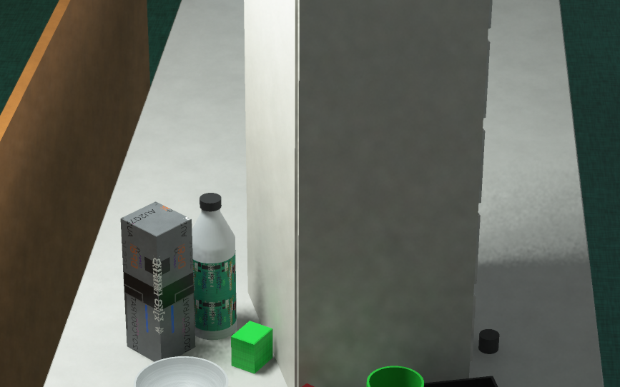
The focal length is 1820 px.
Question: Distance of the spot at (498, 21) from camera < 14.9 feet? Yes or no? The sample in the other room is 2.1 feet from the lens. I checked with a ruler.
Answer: yes

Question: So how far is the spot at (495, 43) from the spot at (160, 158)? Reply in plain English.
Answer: Straight-line distance, the spot at (495, 43) to the spot at (160, 158): 2.5 feet.

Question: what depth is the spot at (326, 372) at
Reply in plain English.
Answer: The distance from the camera to the spot at (326, 372) is 8 feet.

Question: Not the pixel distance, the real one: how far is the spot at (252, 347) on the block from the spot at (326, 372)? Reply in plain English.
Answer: The direct distance between the spot at (252, 347) on the block and the spot at (326, 372) works out to 0.4 feet.

